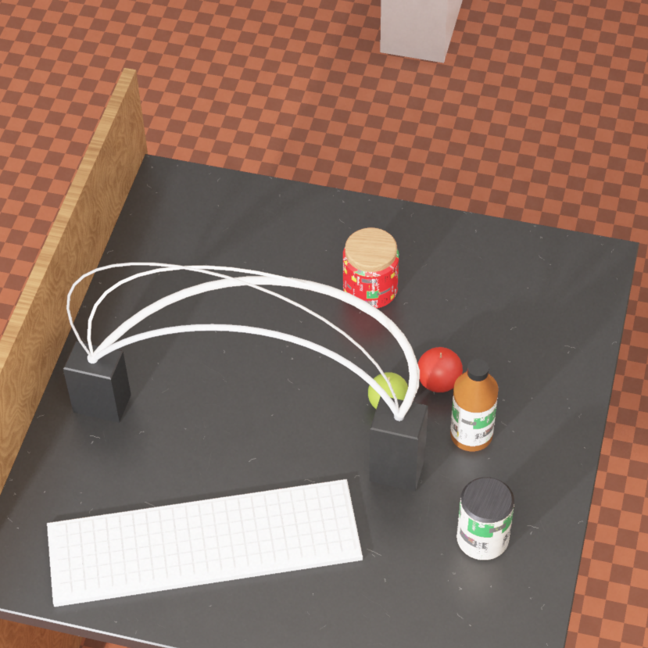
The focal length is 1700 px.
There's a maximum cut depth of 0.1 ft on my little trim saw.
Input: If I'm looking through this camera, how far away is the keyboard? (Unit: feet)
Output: about 7.9 ft
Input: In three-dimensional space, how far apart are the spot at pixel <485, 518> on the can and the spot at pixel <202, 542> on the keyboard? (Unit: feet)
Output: about 1.3 ft
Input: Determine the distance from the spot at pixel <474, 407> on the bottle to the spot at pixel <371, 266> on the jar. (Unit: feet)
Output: about 1 ft
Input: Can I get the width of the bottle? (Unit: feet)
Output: about 0.2 ft
